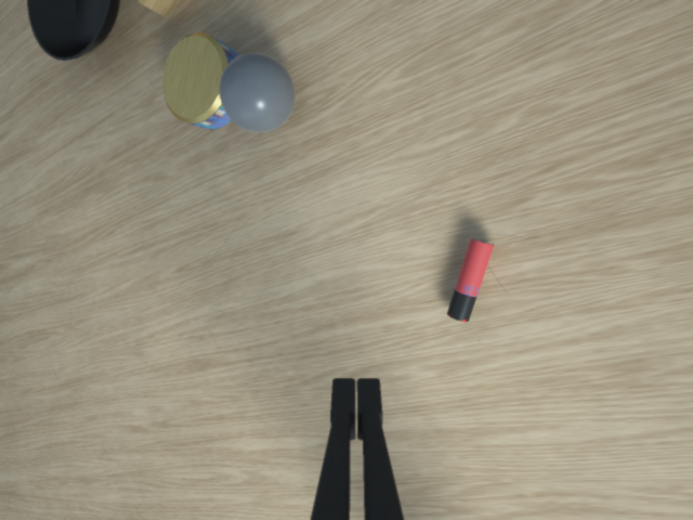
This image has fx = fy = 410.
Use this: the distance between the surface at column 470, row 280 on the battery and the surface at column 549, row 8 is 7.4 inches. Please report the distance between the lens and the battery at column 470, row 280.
11.5 inches
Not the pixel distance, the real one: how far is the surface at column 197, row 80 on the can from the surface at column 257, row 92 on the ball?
3.4 inches
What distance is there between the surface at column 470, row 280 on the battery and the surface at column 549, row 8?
7.4 inches
